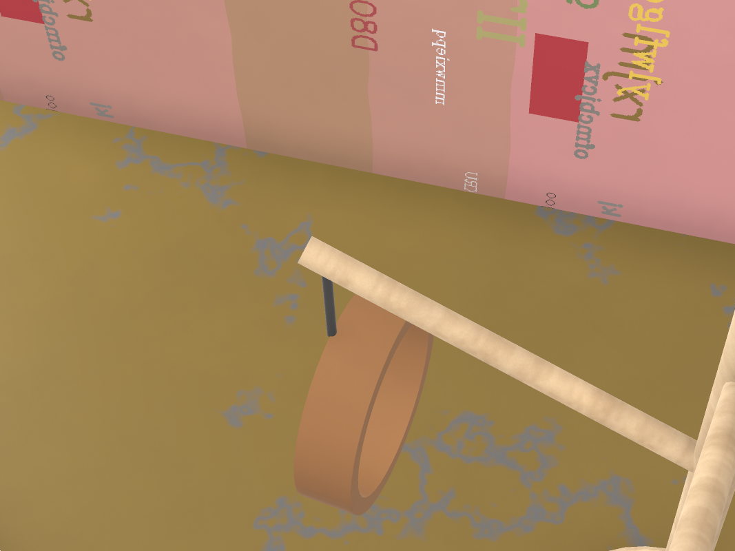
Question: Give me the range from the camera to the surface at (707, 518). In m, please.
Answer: 0.43 meters

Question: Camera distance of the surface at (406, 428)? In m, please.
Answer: 0.655 meters

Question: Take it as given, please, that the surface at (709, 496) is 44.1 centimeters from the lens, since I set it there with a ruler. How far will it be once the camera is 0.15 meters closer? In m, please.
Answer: 0.291 meters

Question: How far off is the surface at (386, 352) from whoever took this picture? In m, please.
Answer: 0.584 meters

